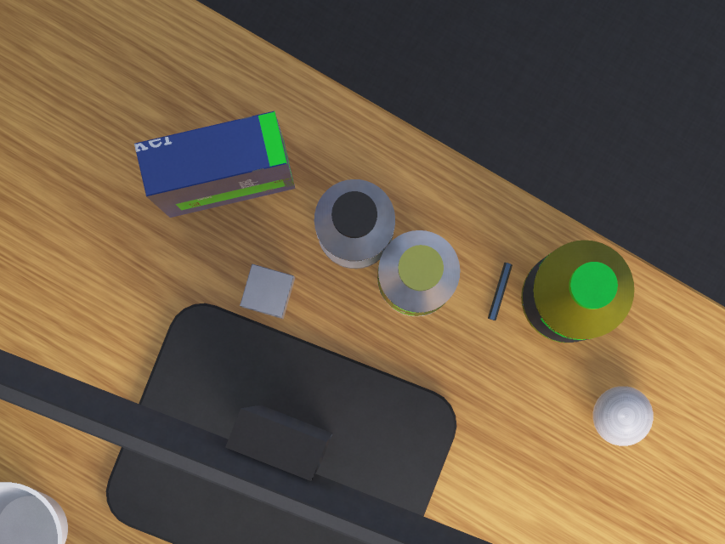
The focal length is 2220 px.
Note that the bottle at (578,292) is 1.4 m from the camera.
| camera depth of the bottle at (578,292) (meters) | 1.4 |
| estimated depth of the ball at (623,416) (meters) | 1.54 |
